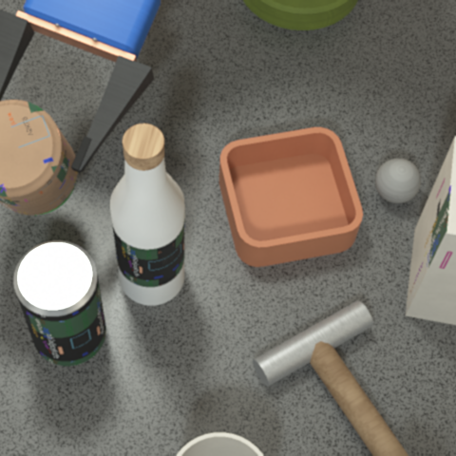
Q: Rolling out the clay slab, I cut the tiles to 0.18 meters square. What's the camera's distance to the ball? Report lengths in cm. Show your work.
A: Real span: about 4.1 cm
Endpoints: (375, 180), (420, 180)
Span in pixels = 420 - 375 = 45 px
Focal length: about 1030 px
Depth = focal length * real span / span in pixels = 1030 * 4.1 / 45 = 93.8 cm
